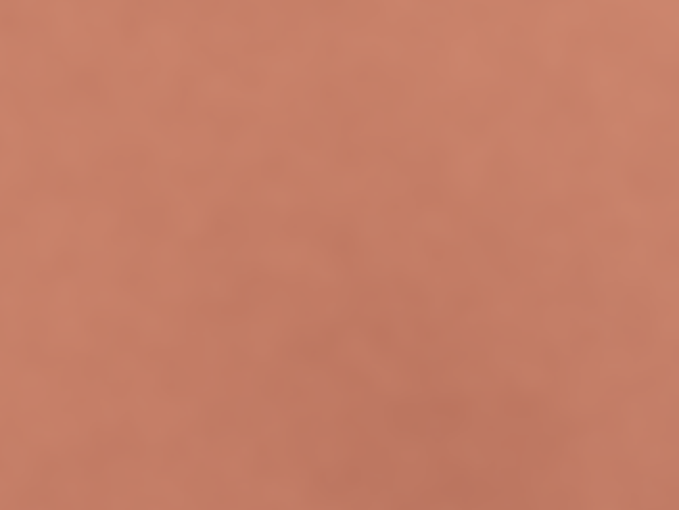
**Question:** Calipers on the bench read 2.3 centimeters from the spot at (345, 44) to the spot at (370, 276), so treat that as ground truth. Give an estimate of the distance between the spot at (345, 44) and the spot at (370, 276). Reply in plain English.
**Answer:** The stated value is 2.3 centimeters.

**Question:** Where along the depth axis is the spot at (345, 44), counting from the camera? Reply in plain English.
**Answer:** 10.5 centimeters from the camera.

